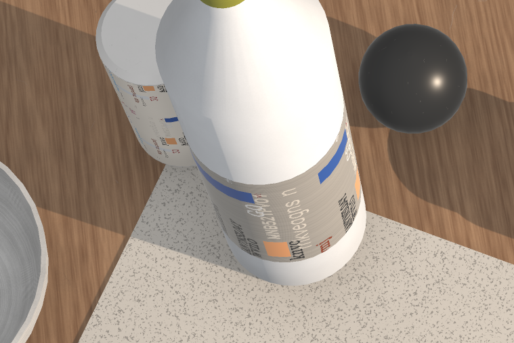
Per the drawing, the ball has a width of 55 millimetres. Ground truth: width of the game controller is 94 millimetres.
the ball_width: 55 millimetres
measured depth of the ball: 948 millimetres
